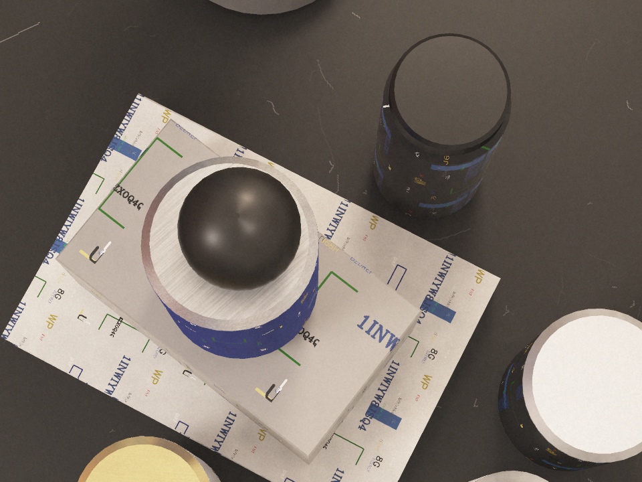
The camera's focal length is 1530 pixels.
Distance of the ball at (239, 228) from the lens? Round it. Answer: Roughly 58 cm from the viewpoint.
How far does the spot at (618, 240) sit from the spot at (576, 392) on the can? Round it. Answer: Close to 15 cm.
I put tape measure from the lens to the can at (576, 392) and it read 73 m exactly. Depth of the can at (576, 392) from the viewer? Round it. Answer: That 73 m doesn't fit this picture. I'd estimate 73 cm.
